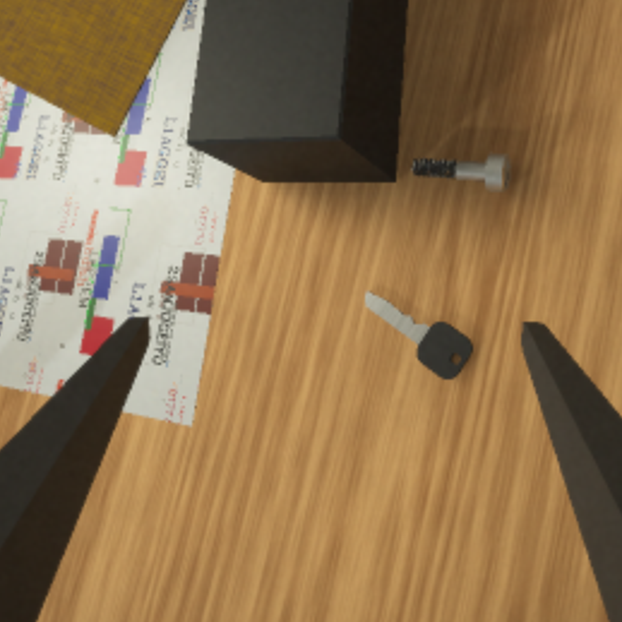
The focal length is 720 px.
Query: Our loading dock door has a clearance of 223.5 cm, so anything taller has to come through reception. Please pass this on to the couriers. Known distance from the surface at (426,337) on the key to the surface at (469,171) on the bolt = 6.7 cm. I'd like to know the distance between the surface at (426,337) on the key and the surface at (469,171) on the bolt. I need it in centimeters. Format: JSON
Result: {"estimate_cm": 6.7}
